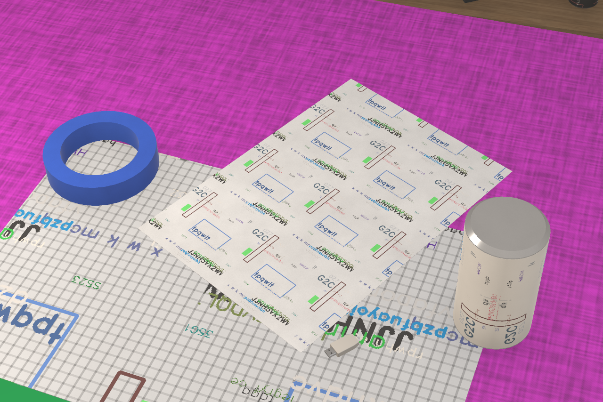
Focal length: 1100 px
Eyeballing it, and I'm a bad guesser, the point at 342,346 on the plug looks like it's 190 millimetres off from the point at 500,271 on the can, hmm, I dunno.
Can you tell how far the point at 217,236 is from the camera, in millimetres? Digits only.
1013
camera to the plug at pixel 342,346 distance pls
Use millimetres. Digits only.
916
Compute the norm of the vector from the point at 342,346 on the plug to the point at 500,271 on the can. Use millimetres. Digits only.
154
